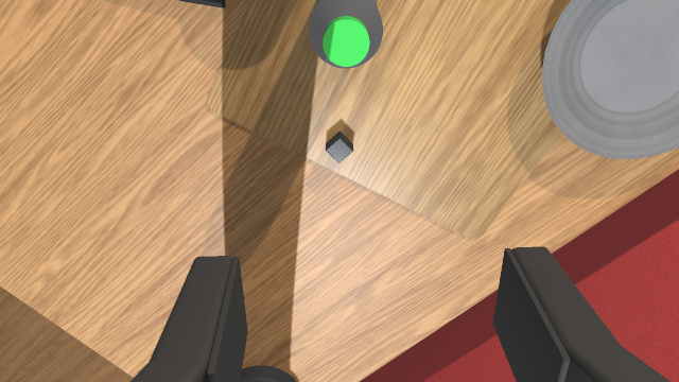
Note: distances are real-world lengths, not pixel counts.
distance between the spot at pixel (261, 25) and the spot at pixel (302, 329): 0.34 meters
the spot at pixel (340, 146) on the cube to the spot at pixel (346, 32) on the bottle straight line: 0.17 meters
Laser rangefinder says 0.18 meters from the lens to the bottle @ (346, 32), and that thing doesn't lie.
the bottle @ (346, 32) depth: 0.18 meters
